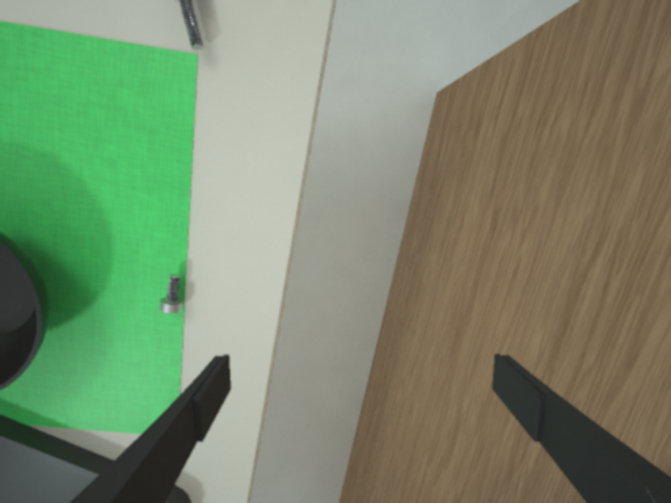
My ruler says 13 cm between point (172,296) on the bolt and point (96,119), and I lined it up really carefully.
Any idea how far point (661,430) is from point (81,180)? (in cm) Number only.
46.3
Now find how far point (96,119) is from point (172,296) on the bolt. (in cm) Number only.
13
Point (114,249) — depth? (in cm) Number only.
25.6
